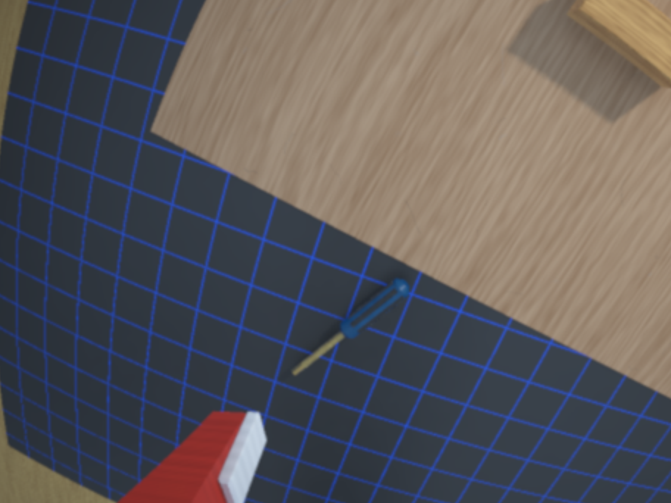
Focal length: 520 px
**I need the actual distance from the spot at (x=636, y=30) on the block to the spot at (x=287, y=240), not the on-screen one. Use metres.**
It's about 0.235 meters.

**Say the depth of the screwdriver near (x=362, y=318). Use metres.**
The camera is 0.315 meters from the screwdriver near (x=362, y=318).

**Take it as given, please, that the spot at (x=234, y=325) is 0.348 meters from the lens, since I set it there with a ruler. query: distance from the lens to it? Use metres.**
That's 0.348 meters.

